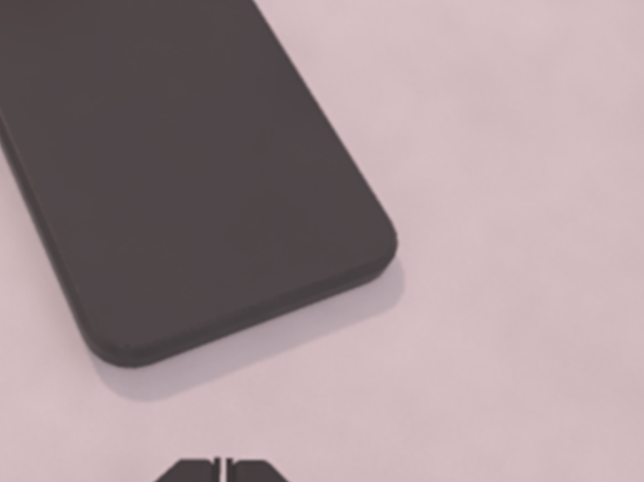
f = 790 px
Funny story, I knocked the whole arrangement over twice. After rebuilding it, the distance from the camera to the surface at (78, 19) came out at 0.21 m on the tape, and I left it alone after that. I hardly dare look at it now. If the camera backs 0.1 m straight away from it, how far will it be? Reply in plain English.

That comes to 0.31 m.

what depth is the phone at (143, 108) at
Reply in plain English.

The z-distance from the camera to the phone at (143, 108) is 0.201 m.

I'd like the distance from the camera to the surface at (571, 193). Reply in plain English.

The distance from the camera to the surface at (571, 193) is 0.239 m.

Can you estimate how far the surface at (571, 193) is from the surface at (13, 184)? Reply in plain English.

Between the surface at (13, 184) and the surface at (571, 193), the distance is 0.156 m.

